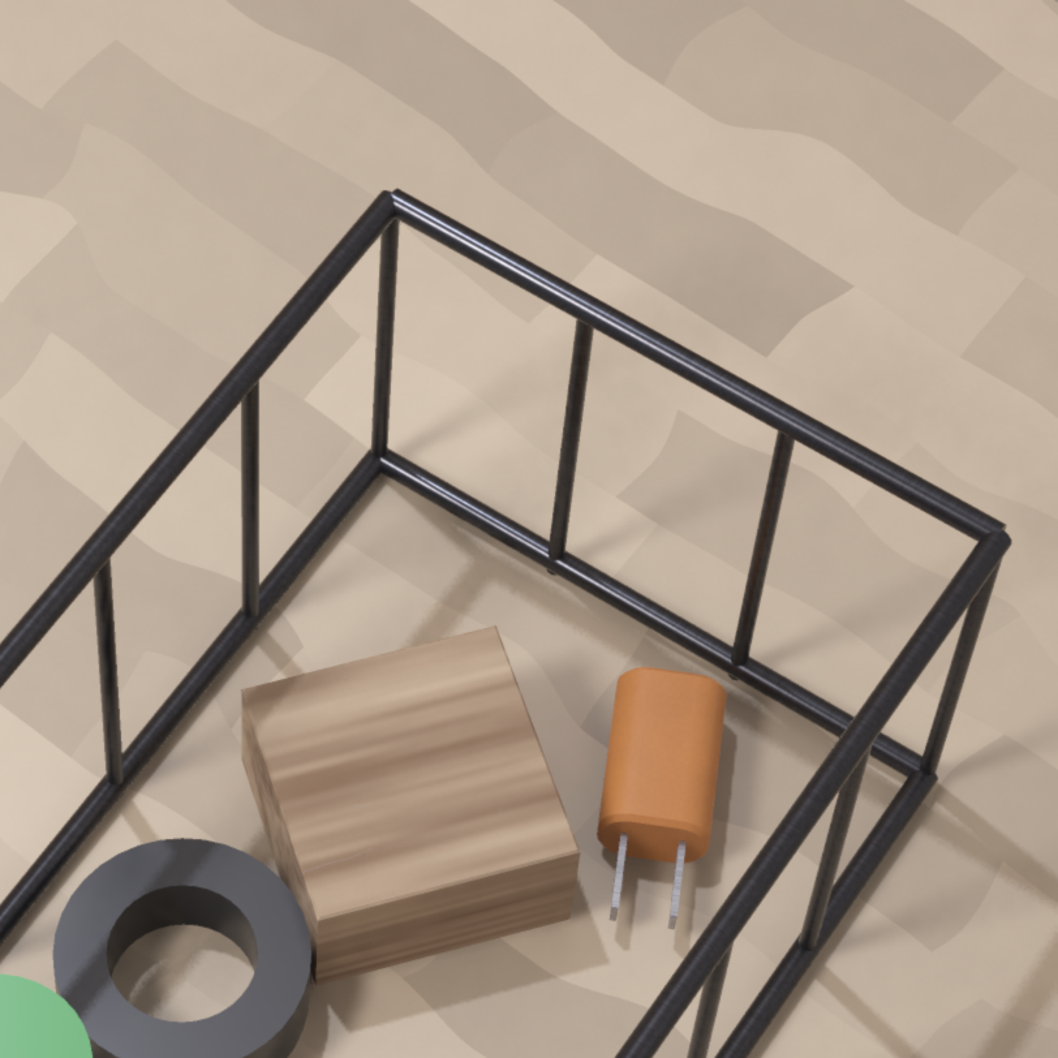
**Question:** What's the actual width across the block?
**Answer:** 6.3 centimeters

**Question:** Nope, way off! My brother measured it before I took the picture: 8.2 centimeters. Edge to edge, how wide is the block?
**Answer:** 8.2 centimeters

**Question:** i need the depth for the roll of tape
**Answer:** 110.9 centimeters

